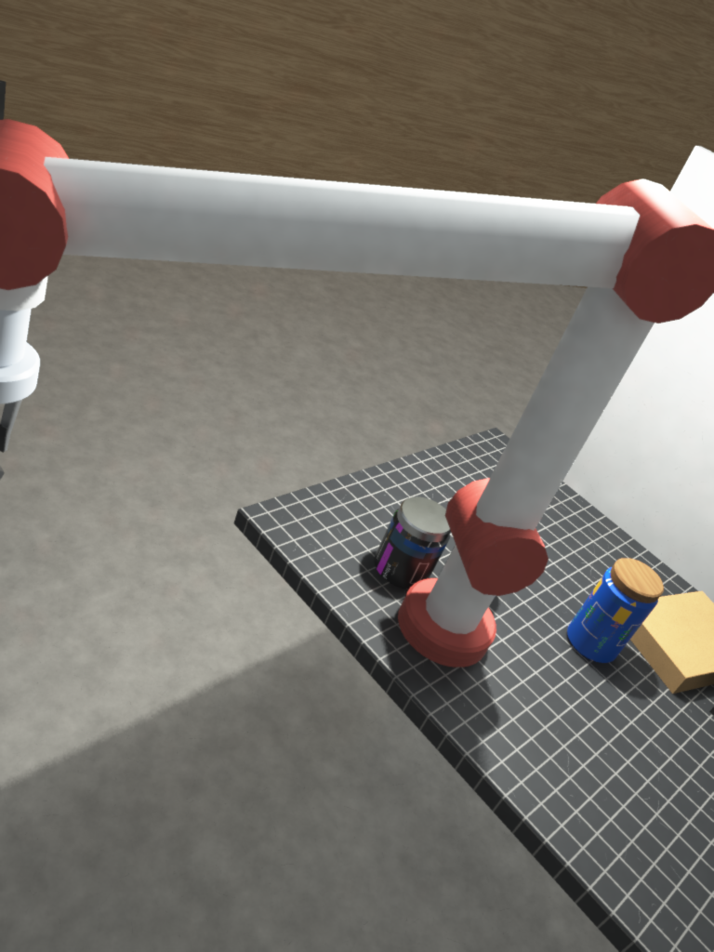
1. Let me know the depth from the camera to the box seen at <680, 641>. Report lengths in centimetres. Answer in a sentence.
Relative to the camera, the box seen at <680, 641> sits at a depth of 109.9 centimetres.
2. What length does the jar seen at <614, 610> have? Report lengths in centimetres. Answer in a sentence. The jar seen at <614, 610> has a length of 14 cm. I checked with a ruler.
Along its longest axis, the jar seen at <614, 610> measures 14 centimetres.
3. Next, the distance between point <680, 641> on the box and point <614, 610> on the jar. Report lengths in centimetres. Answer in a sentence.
Going straight from point <680, 641> on the box to point <614, 610> on the jar covers 15.3 centimetres.
